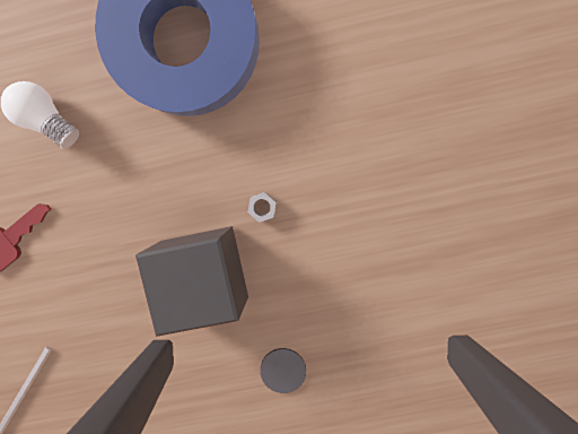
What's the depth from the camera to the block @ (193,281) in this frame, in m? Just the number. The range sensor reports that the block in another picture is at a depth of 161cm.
0.194
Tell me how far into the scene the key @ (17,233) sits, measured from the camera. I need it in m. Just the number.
0.23
